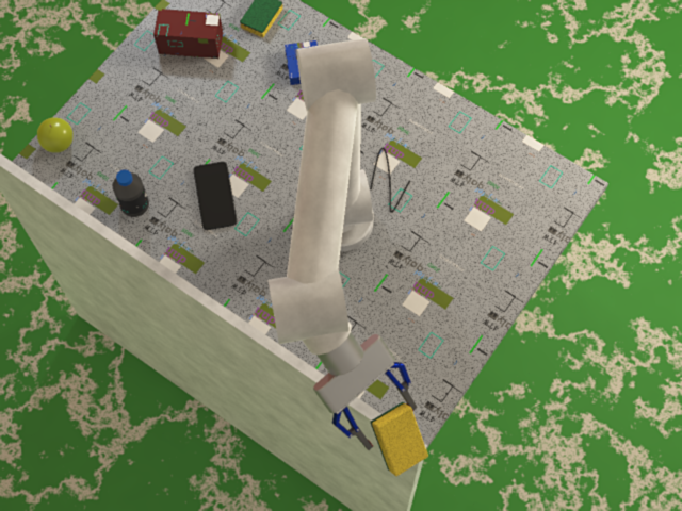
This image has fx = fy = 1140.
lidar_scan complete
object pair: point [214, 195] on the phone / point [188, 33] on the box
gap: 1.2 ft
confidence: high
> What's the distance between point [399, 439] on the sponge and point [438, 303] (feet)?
1.3
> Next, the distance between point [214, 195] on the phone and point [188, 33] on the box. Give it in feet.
1.2
